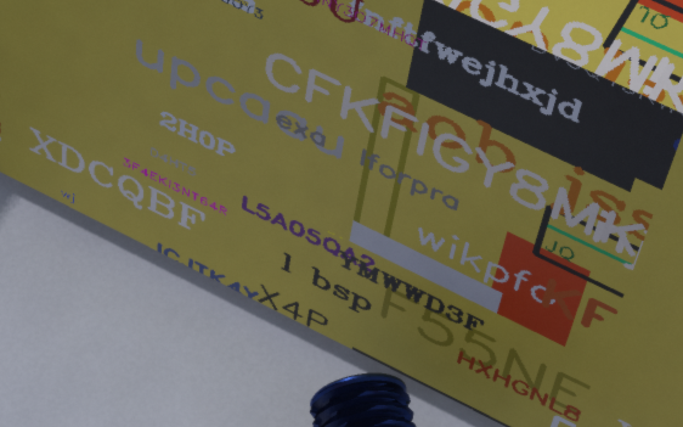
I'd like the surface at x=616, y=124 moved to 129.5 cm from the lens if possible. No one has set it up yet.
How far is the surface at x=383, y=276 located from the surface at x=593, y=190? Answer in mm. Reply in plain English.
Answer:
Straight-line distance, the surface at x=383, y=276 to the surface at x=593, y=190: 52 millimetres.
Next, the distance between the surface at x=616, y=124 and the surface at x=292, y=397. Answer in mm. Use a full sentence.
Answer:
Taking depth into account, the surface at x=616, y=124 and the surface at x=292, y=397 are 98 millimetres apart.
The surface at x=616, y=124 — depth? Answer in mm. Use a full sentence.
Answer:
The camera is separated from the surface at x=616, y=124 by 329 millimetres.
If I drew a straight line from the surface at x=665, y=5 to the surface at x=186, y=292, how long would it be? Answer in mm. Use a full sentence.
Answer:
The segment joining the surface at x=665, y=5 and the surface at x=186, y=292 has a length of 117 millimetres.
